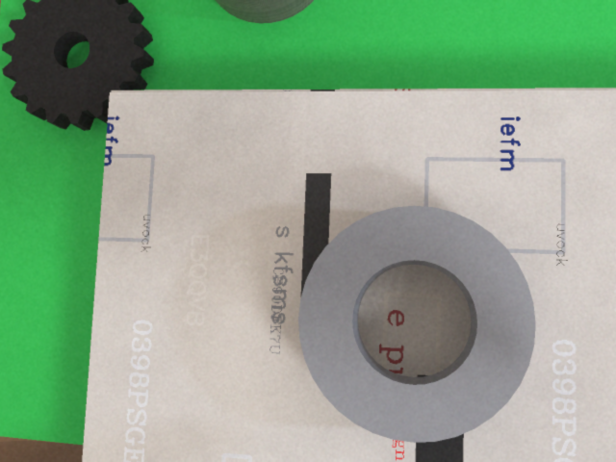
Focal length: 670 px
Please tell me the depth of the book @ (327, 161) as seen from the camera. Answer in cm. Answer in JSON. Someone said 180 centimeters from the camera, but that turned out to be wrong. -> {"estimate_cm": 20.2}
